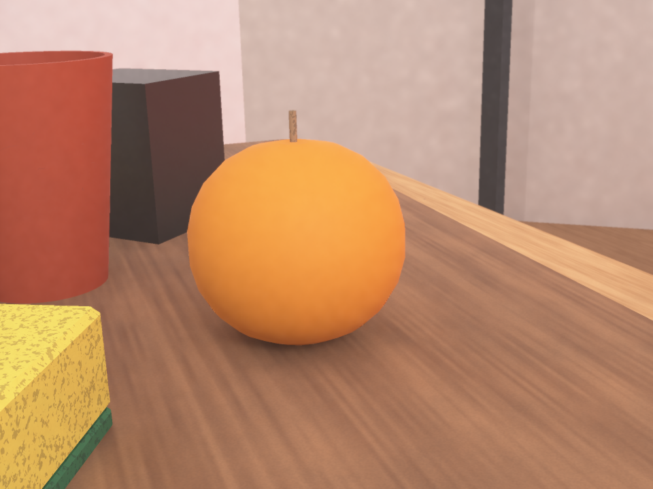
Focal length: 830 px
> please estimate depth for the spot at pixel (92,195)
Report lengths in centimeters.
Looks like 32.8 cm.
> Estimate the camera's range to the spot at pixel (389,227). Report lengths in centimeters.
Somewhere near 26.3 cm.
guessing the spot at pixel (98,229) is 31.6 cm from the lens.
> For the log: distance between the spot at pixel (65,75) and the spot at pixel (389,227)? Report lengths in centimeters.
approx 13.3 cm
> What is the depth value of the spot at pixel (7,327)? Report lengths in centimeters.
Roughly 21.1 cm.
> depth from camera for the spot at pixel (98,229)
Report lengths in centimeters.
I'd say 33.6 cm.
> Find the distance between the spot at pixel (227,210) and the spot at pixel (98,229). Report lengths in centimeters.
approx 10.2 cm
